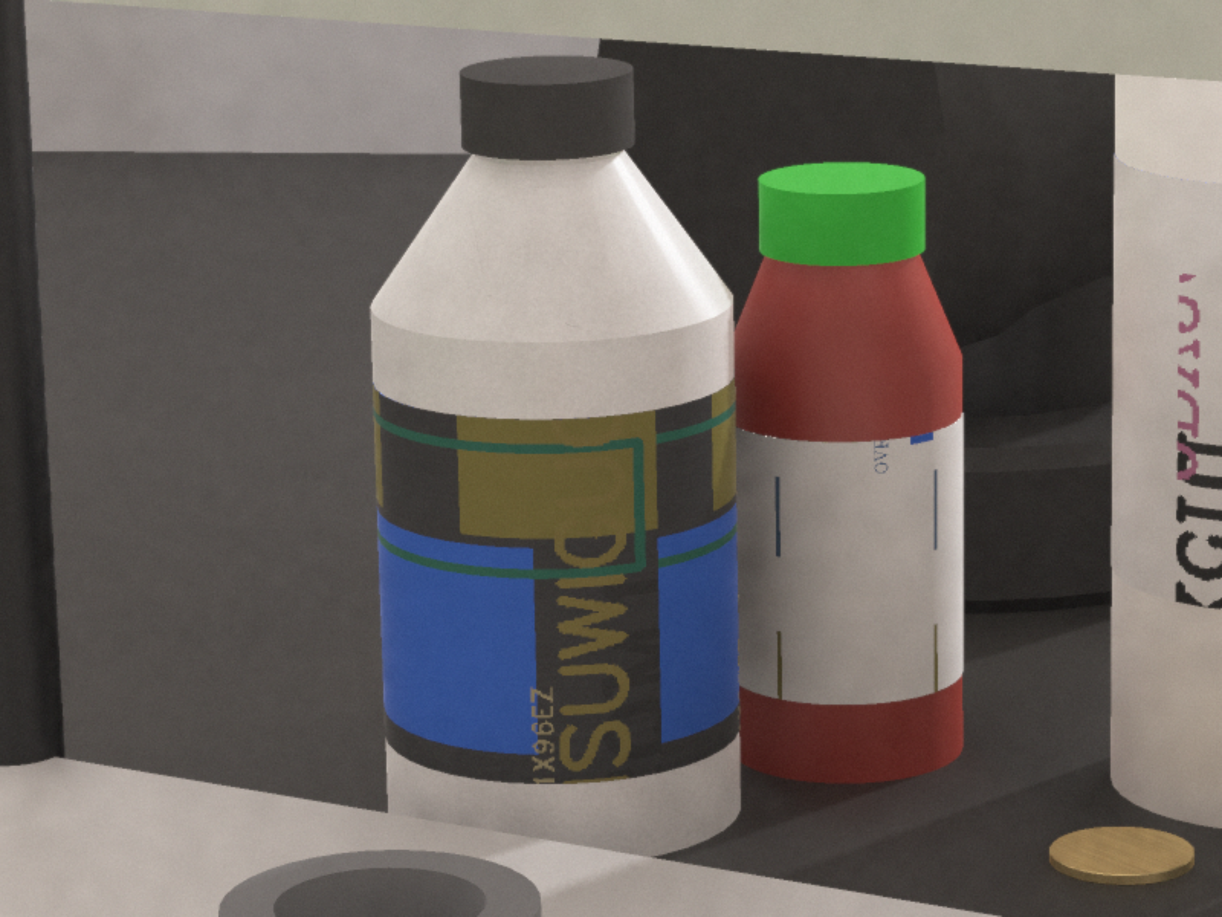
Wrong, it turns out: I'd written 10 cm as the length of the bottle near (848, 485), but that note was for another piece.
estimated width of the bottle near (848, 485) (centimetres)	4
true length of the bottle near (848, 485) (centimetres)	11
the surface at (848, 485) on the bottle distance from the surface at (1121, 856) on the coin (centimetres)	8
